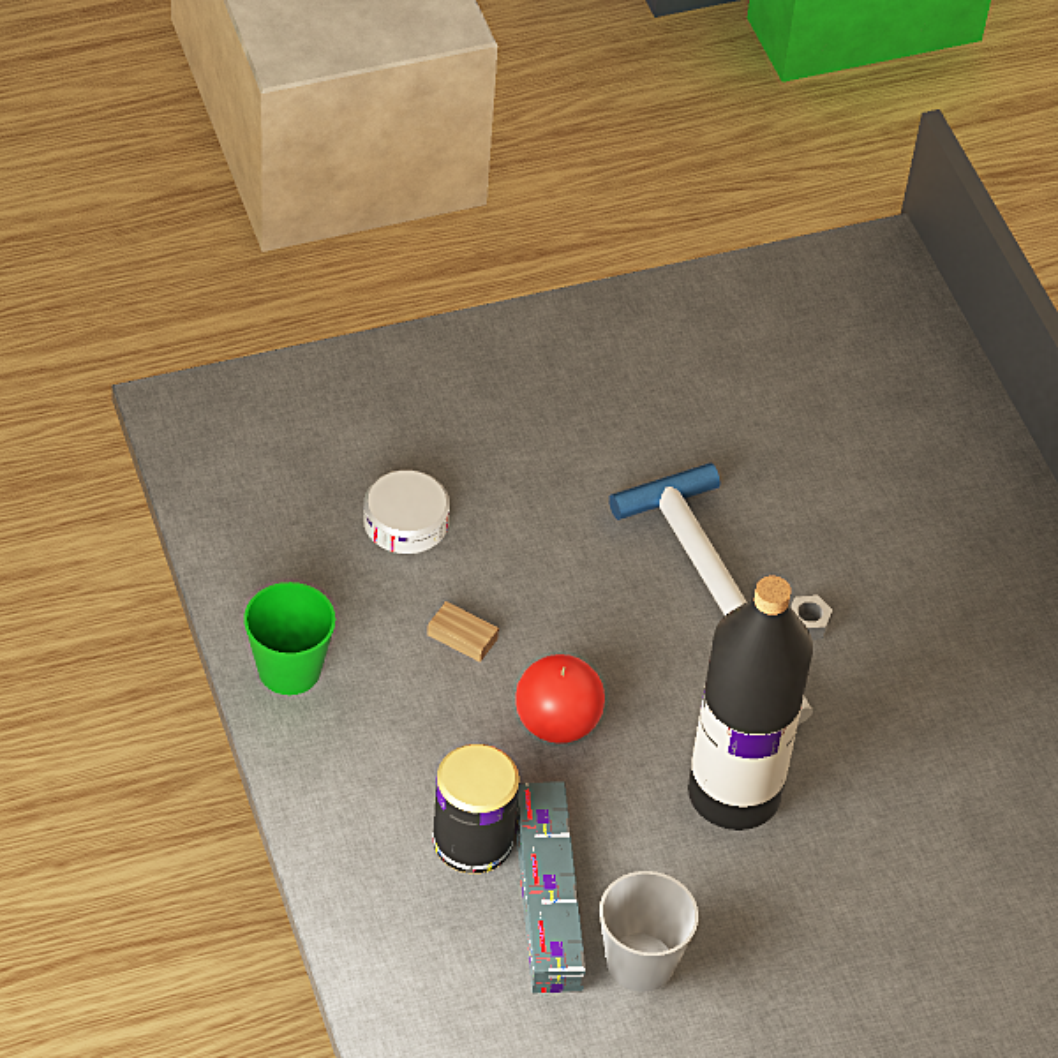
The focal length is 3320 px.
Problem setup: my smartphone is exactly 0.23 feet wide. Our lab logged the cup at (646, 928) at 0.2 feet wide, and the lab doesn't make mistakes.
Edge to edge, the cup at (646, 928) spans 0.2 feet.
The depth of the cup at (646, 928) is 7.3 feet.
